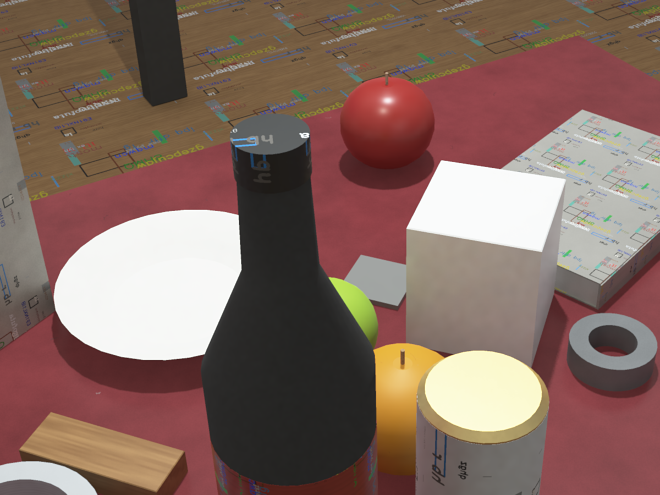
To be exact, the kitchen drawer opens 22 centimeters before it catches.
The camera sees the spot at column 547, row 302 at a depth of 77 centimeters.
